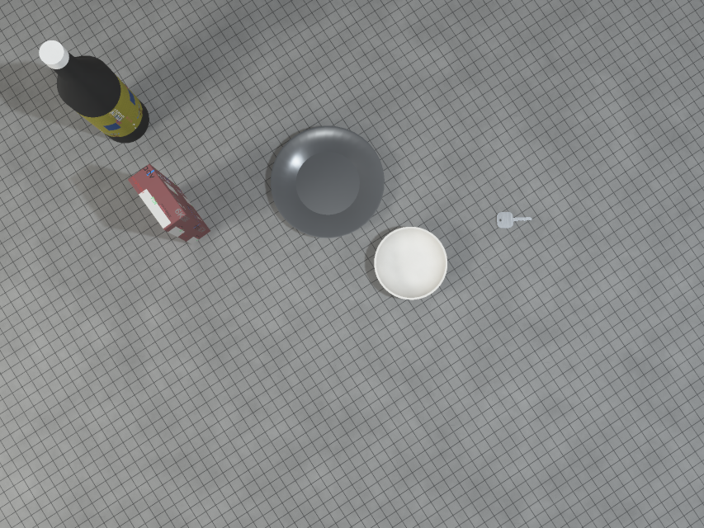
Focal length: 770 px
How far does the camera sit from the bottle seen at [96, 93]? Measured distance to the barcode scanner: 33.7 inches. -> Maybe 40.3 inches.
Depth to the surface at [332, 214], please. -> Somewhere near 47.6 inches.
